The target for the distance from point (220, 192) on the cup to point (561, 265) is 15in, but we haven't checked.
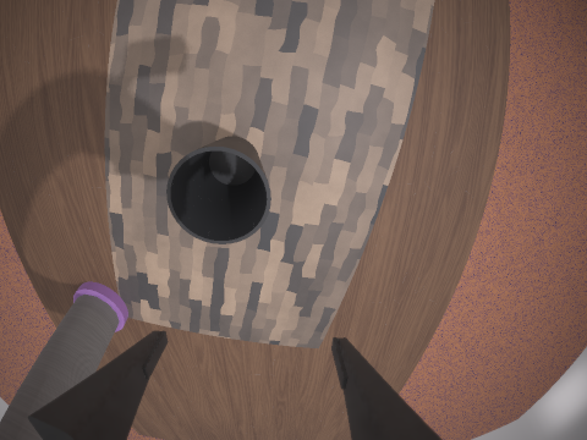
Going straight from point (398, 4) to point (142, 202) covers 13in.
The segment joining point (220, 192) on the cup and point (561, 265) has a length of 91in.
